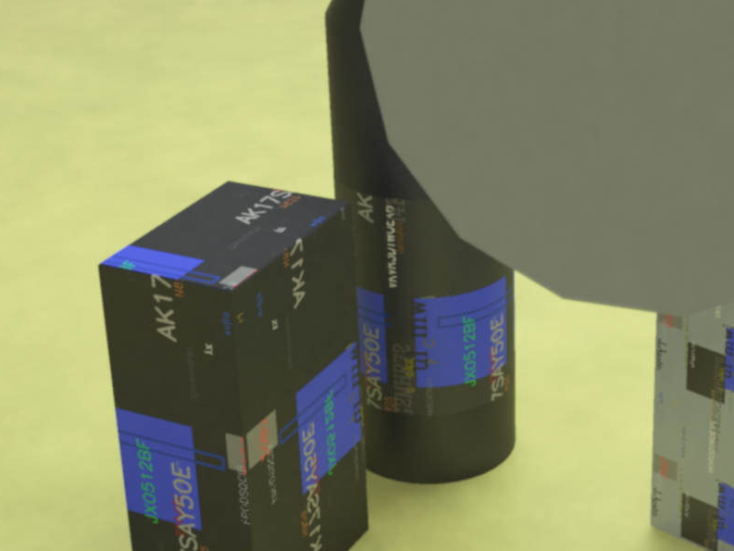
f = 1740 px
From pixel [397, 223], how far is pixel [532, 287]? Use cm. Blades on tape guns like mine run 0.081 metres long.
approx. 27.5 cm
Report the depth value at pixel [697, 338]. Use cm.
approx. 76.9 cm
